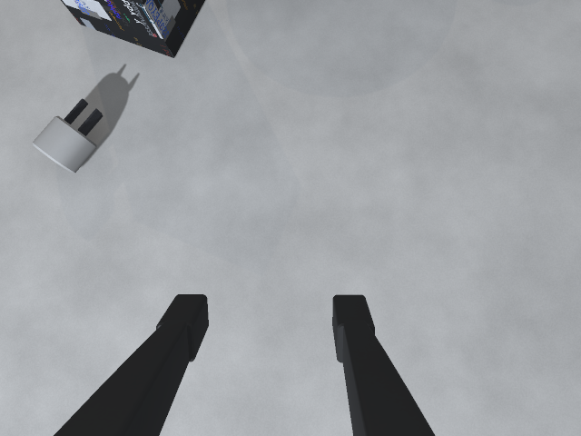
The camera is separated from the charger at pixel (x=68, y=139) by 28.8 centimeters.
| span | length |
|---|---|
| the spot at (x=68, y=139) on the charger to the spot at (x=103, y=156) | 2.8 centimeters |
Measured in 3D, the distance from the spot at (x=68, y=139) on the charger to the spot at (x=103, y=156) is 2.8 centimeters.
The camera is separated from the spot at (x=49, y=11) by 34 centimeters.
